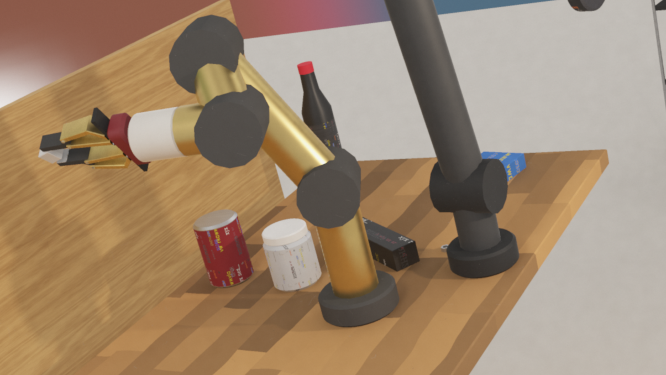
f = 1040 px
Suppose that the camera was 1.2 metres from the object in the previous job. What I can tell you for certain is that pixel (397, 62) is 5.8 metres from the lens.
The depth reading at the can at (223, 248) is 1.6 metres.
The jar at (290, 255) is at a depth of 1.6 metres.
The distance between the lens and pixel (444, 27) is 6.3 metres.
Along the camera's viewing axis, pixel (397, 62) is 5.8 metres out.
